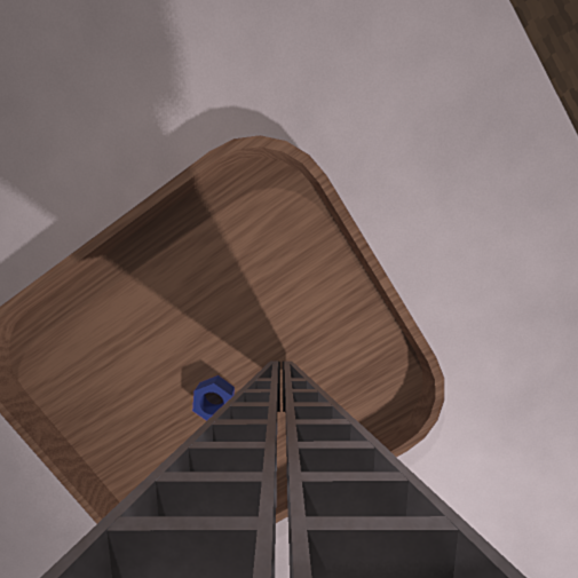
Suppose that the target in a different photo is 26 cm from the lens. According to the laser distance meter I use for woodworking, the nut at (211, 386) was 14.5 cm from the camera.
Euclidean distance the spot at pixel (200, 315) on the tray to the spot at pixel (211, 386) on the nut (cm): 3.7
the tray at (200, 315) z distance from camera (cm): 15.1
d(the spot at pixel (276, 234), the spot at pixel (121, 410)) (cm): 12.9
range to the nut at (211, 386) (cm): 14.5
